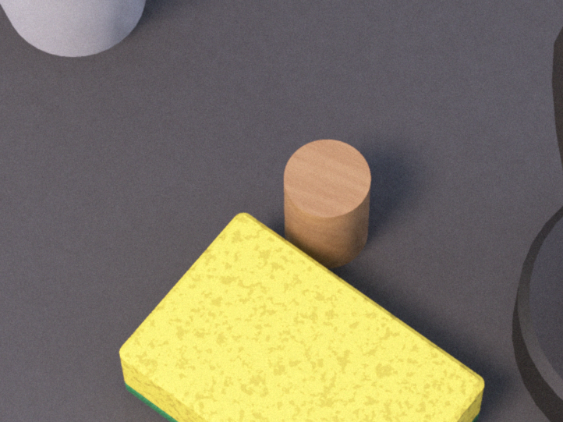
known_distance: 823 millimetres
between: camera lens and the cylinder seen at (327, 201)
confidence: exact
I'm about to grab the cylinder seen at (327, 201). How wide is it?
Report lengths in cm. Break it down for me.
Distance = 82.3 cm (your figure)
Opposite edges: (285, 203), (369, 203)
Size in the image = 369 − 285 = 84 px
Focal length ≈ 2490 px
True size = distance × size in the image / focal length = 82.3 × 84 / 2490 = 2.8 cm
